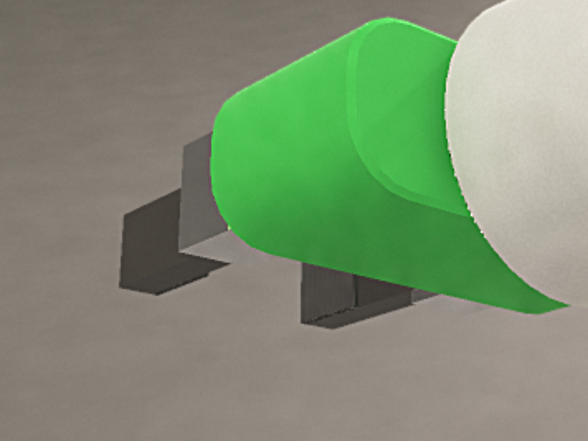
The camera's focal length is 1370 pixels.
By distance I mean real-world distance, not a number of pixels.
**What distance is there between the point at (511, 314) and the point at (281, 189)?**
About 68.4 centimeters.

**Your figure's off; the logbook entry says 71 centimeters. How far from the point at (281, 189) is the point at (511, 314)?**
71 centimeters.

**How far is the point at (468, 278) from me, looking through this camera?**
About 34 centimeters.

